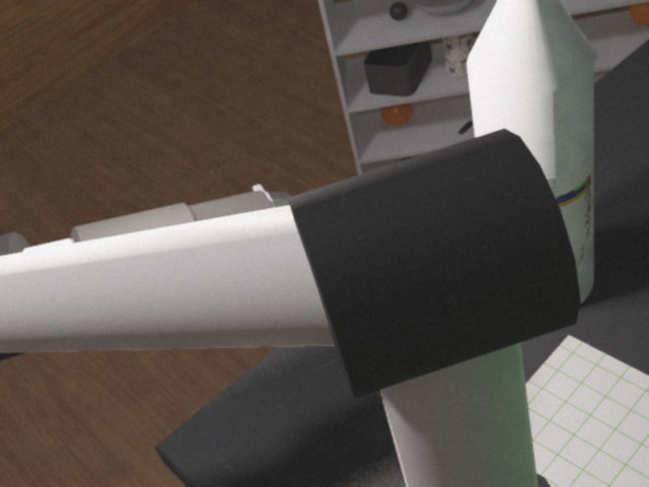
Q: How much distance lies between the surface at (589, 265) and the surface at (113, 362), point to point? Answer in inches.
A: A string stretched from the surface at (589, 265) to the surface at (113, 362) would measure 61 inches.
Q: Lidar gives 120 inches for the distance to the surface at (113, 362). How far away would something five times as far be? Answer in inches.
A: That would be 600 inches.
